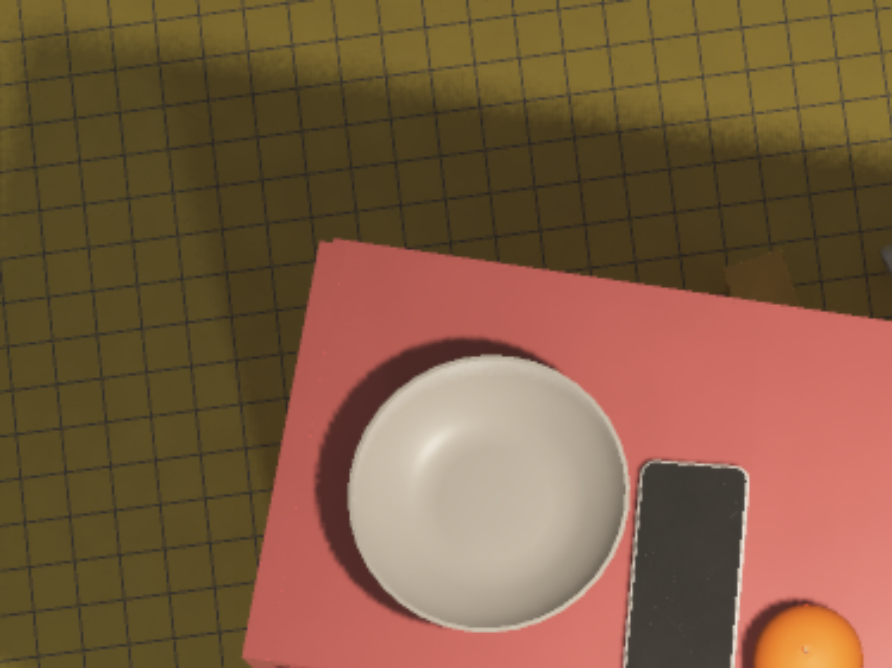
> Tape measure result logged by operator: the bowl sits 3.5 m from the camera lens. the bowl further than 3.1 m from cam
yes
